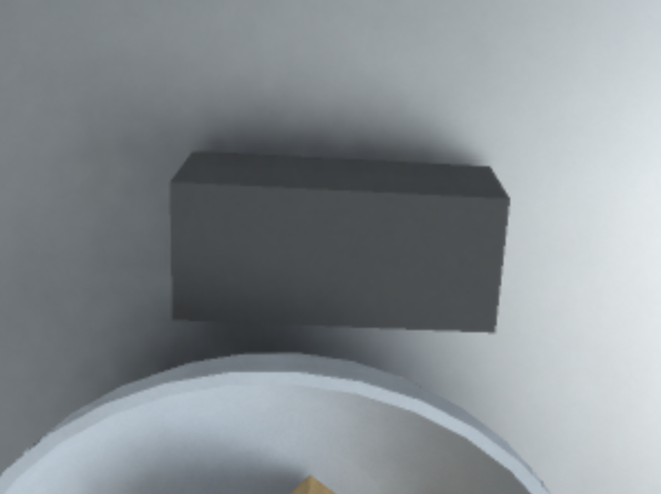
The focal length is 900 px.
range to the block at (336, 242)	8.1 inches
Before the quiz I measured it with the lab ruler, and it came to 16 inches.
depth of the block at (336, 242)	16 inches
